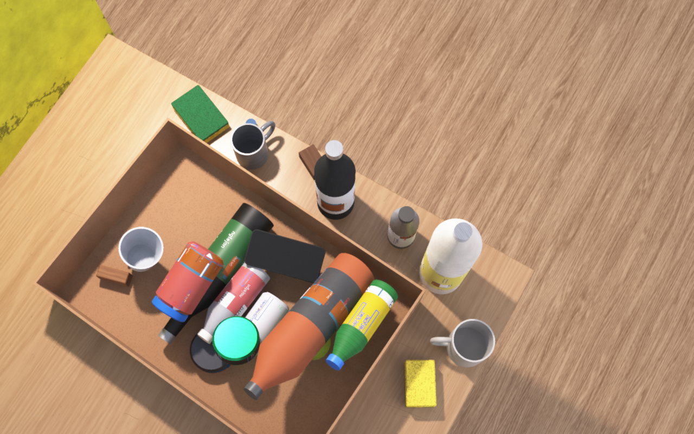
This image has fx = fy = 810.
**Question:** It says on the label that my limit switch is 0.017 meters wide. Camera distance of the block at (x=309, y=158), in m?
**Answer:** About 1.66 meters.

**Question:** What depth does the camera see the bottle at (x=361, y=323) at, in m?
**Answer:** About 1.45 meters.

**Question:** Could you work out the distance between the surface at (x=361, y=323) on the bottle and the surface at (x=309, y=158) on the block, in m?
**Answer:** About 0.39 meters.

